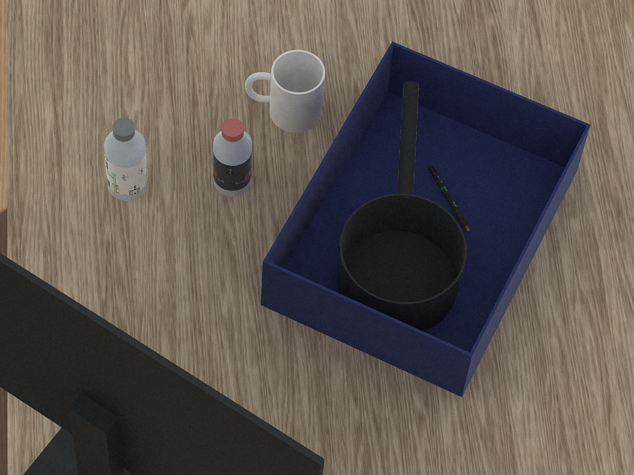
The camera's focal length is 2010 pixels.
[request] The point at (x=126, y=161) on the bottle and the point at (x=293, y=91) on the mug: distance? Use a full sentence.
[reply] The Euclidean distance from the point at (x=126, y=161) on the bottle to the point at (x=293, y=91) on the mug measures 1 foot.
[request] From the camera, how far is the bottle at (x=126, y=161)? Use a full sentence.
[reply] In camera coordinates, the bottle at (x=126, y=161) has a depth of 9 feet.
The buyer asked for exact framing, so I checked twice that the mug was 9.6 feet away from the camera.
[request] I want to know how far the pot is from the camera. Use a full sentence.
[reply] The distance between the lens and the pot is 9.2 feet.
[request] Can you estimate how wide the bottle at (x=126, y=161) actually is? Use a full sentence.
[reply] Measured across, the bottle at (x=126, y=161) comes to 0.2 feet.
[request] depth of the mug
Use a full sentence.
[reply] In camera coordinates, the mug has a depth of 9.6 feet.
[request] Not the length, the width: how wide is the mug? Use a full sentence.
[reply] In reality, the mug is 0.3 feet wide.
